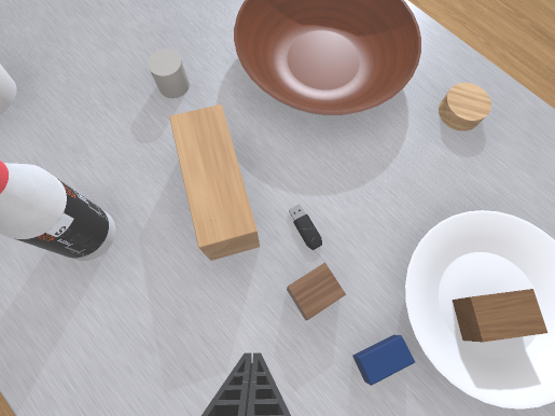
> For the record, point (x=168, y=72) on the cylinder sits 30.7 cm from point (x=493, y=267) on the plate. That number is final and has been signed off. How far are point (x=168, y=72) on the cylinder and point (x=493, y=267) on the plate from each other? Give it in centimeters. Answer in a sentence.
You said it's 30.7 cm.
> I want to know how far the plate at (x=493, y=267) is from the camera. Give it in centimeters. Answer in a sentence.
It's 28.5 cm away.
